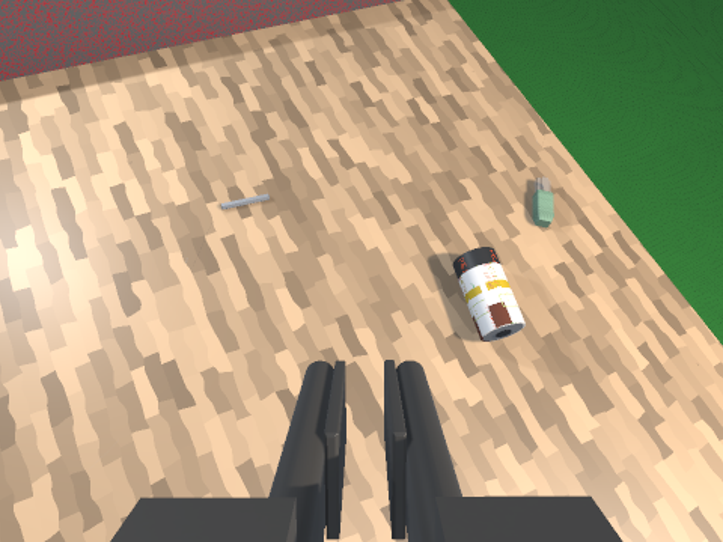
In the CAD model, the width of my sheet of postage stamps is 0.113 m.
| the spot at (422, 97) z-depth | 0.508 m |
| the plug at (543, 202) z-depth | 0.456 m |
